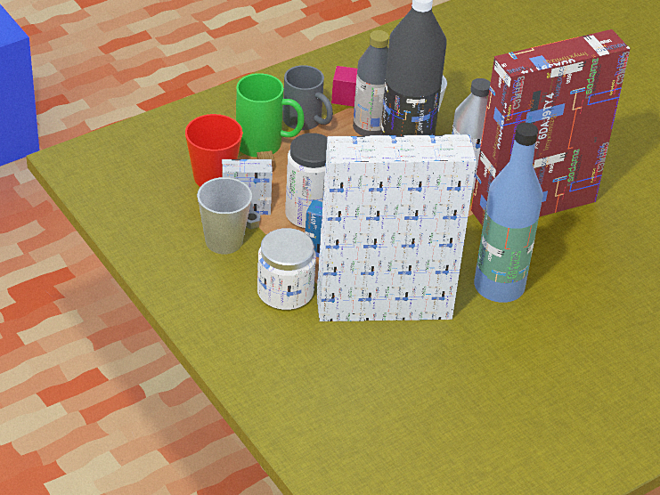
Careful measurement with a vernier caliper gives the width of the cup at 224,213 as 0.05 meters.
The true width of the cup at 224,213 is 0.05 meters.
